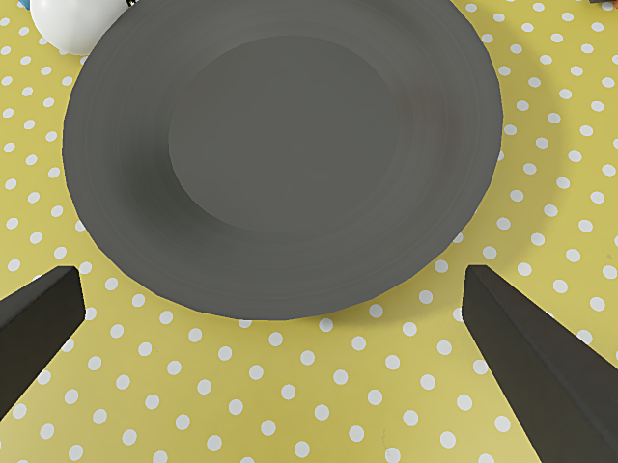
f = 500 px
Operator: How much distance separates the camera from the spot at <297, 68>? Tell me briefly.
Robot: The spot at <297, 68> sits 225 millimeters from the camera.
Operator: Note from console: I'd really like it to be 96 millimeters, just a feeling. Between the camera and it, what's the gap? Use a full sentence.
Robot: The z-distance from the camera to the spot at <297, 68> is 225 millimeters.
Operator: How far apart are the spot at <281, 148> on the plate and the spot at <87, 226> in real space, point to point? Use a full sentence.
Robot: A string stretched from the spot at <281, 148> on the plate to the spot at <87, 226> would measure 83 millimeters.
